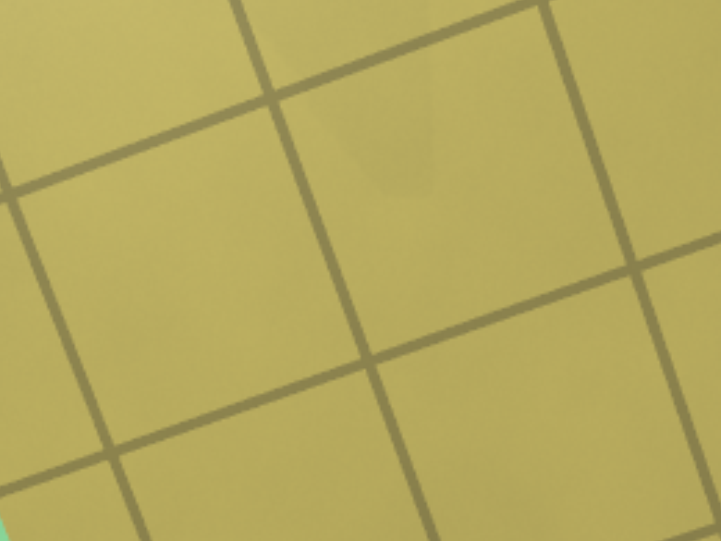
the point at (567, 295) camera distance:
6.9 inches
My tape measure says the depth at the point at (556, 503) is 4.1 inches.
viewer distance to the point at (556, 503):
4.1 inches
